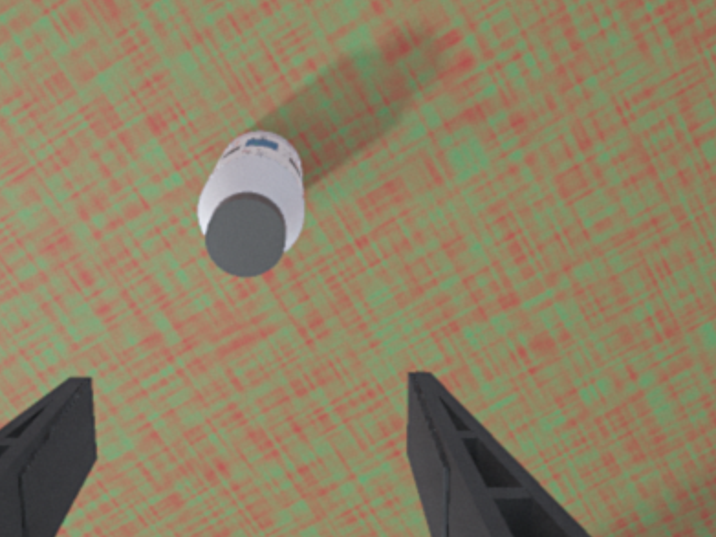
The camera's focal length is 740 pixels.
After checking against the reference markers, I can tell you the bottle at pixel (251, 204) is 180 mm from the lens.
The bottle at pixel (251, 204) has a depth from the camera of 180 mm.
